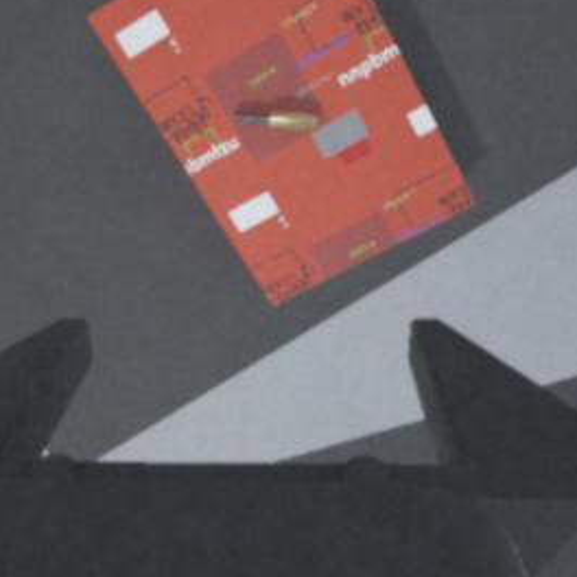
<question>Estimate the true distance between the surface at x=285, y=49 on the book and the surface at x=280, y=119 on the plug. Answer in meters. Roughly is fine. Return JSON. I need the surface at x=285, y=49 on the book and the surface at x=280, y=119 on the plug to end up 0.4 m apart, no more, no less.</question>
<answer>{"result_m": 0.03}</answer>
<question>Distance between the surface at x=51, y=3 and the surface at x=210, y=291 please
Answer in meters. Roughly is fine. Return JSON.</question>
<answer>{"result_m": 0.18}</answer>
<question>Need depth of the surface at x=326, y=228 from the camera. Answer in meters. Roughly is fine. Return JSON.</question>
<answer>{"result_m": 0.31}</answer>
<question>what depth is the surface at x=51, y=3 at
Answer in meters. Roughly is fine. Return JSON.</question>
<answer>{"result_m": 0.29}</answer>
